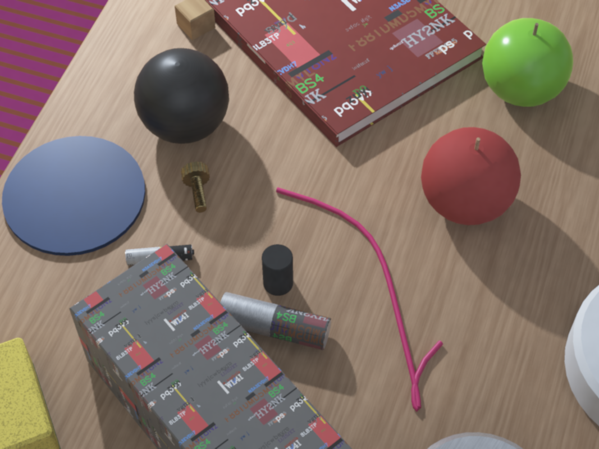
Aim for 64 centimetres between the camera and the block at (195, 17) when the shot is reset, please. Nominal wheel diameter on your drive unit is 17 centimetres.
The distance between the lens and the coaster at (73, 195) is 79 centimetres.
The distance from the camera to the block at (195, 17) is 86 centimetres.
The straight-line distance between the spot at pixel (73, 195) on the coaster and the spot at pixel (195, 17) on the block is 17 centimetres.
